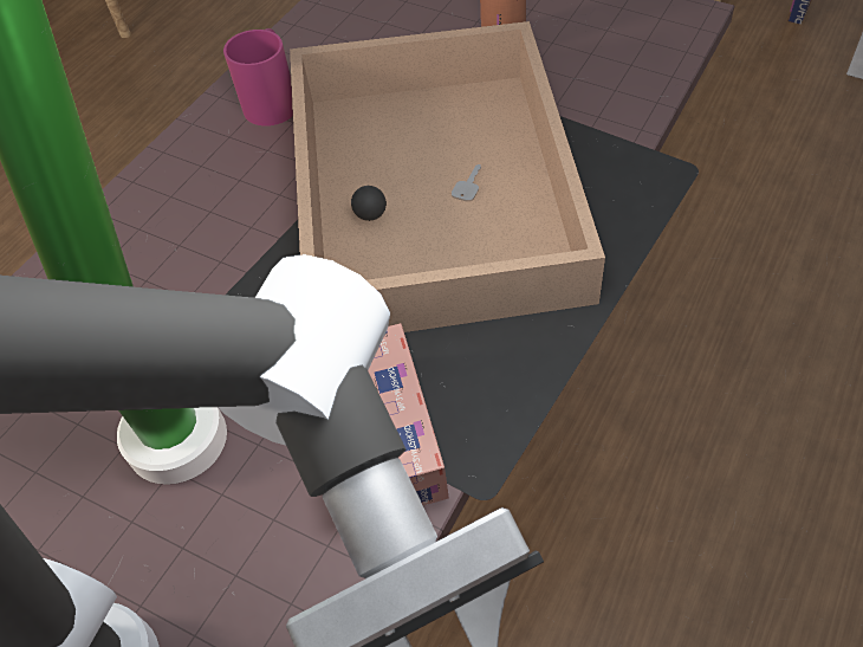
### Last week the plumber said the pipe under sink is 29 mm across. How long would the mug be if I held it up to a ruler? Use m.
Approximately 0.115 metres

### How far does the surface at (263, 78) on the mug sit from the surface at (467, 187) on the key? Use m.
Approximately 0.282 metres

